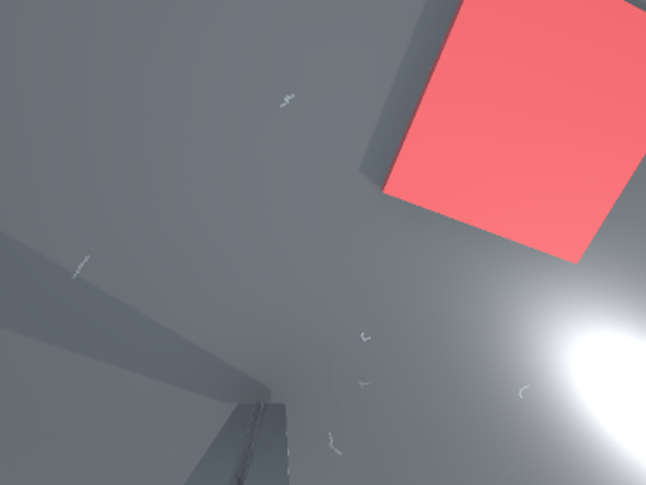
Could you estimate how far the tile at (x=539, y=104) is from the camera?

10.4 cm

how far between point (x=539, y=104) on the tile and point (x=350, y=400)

11.9 cm

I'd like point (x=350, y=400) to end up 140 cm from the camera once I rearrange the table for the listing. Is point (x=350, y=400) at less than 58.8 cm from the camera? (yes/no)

yes

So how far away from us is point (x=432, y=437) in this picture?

15.2 cm

